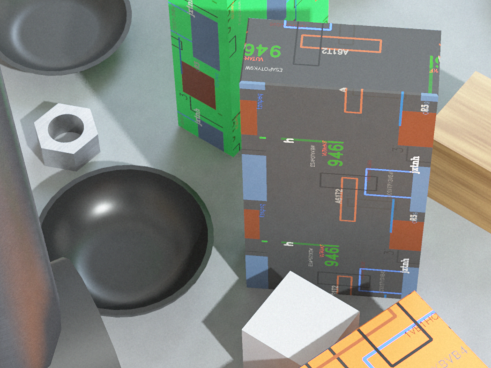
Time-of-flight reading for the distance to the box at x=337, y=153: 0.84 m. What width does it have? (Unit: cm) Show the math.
Depth = 84.0 cm (as stated)
Endpoints: (242, 153), (430, 165)
Apparent size = √((430 − 242)² + (165 − 153)²) = 188 px
Focal length ≈ 1740 px
True size = depth × apparent size / focal length = 84.0 × 188 / 1740 = 9.1 cm
